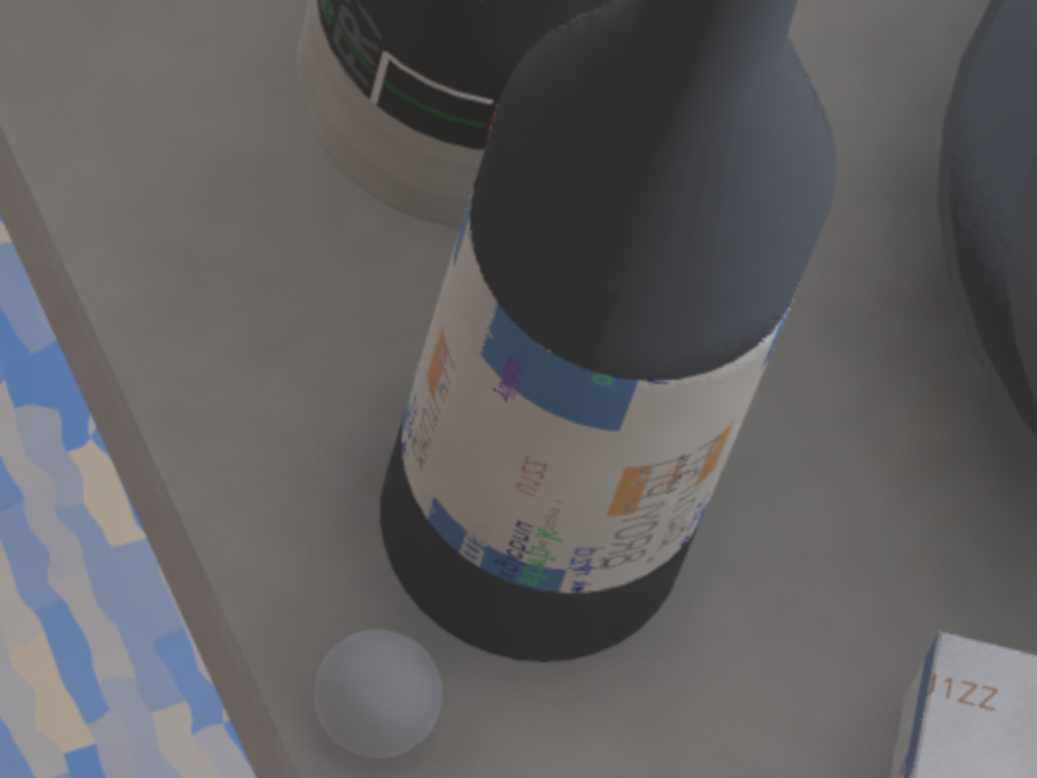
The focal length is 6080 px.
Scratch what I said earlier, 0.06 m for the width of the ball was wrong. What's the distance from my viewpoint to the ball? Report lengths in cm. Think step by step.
Actual span ≈ 3.0 cm
Edge pixels: (315, 693), (440, 693)
Apparent span = 440 - 315 = 125 px
Distance = focal length * actual span / apparent span = 6080 * 3.0 / 125 = 145.9 cm
